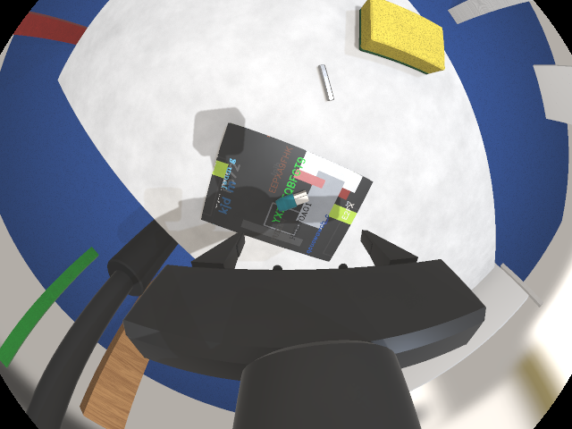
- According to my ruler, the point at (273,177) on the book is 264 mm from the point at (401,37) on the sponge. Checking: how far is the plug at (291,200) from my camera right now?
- approximately 263 mm
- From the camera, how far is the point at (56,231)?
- approximately 1311 mm
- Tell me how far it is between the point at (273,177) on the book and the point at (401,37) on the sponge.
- 264 mm
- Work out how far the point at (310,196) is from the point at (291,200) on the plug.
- approximately 31 mm
